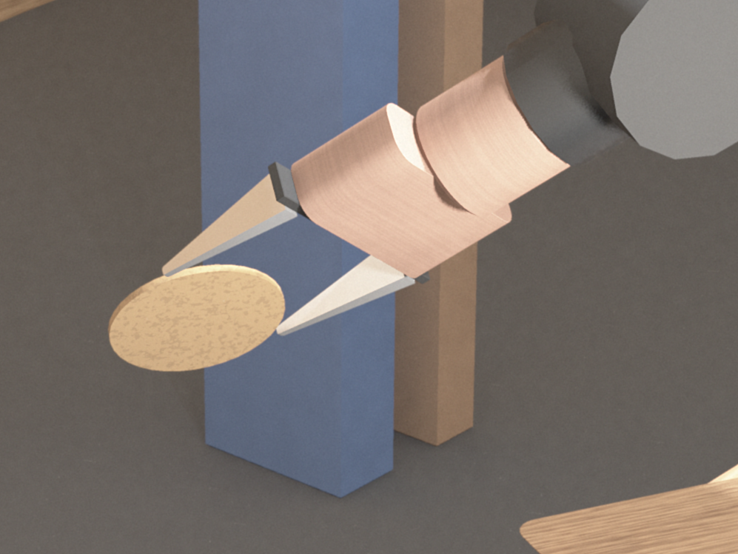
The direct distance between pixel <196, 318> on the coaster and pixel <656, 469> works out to 2.03 meters.
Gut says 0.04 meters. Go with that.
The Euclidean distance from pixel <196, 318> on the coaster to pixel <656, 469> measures 2.03 meters.
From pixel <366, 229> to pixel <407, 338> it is 2.06 meters.
